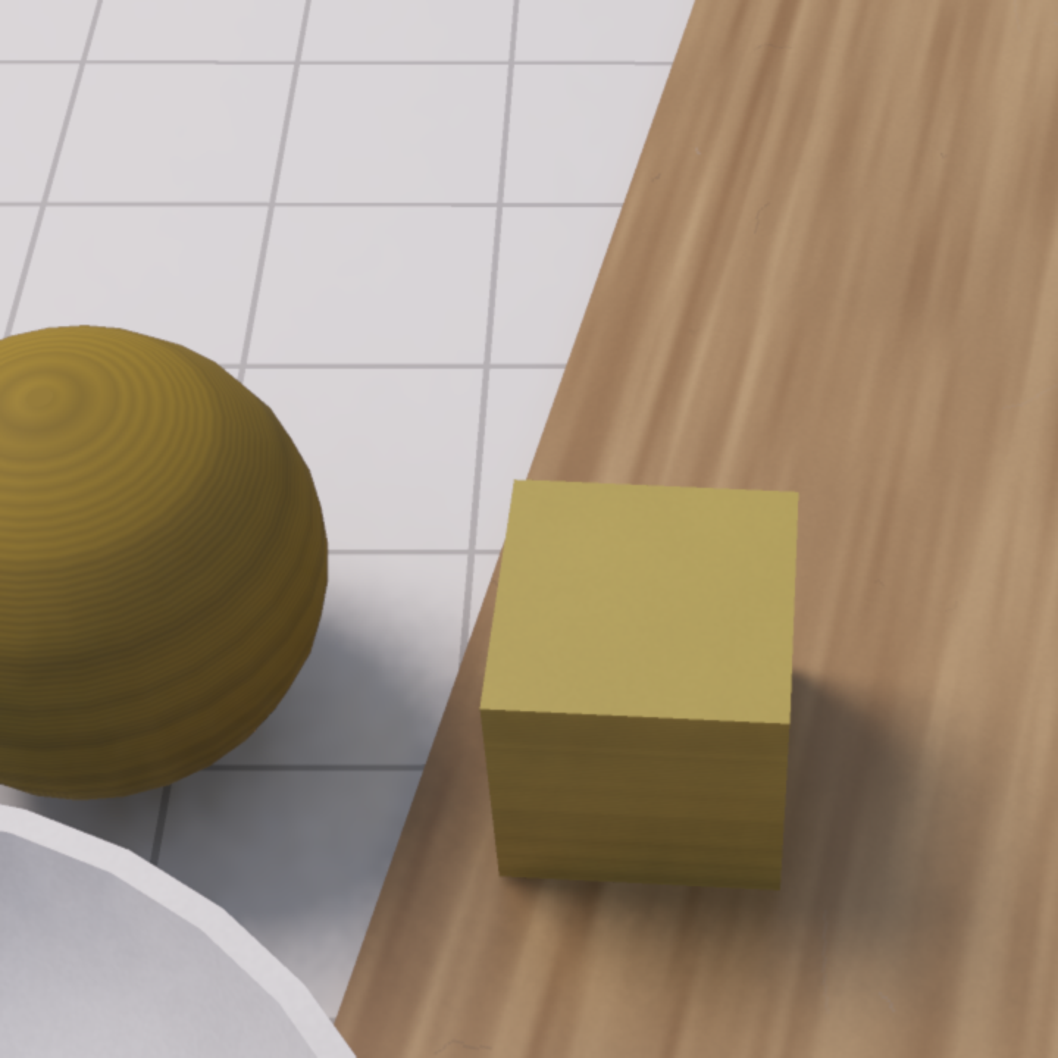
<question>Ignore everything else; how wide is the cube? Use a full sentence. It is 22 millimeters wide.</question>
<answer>The cube measures 22 millimeters across.</answer>
